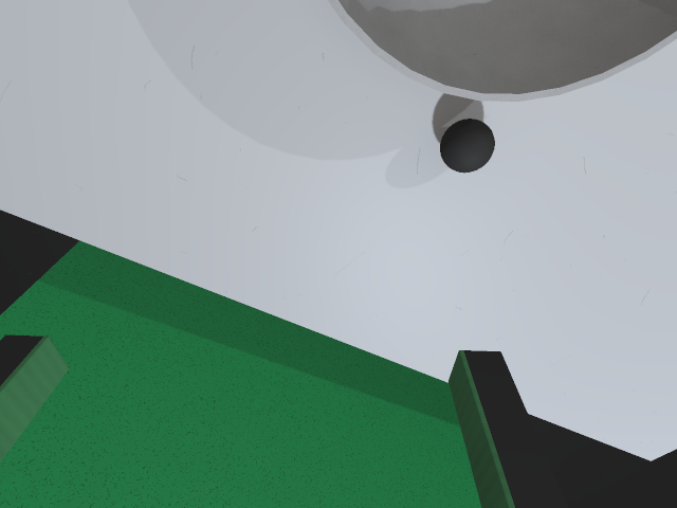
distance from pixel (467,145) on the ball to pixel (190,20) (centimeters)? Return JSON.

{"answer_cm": 15.3}

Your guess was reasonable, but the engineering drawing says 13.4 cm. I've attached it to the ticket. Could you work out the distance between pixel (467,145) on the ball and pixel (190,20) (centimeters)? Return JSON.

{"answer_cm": 13.4}

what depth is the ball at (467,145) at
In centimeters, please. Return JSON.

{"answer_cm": 16.6}

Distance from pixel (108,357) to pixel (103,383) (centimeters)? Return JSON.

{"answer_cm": 2.9}

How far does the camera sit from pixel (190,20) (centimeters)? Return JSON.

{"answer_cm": 15.8}

